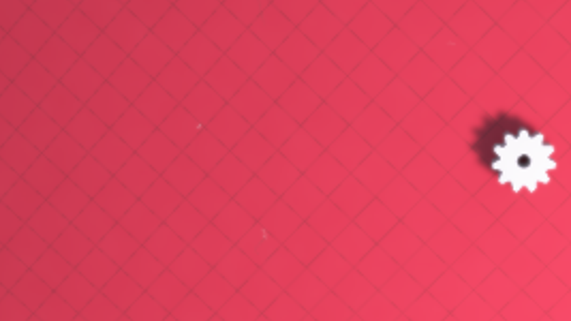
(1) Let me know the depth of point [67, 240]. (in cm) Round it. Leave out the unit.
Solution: 48
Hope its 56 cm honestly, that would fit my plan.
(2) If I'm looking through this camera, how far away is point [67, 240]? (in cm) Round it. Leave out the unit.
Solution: 48
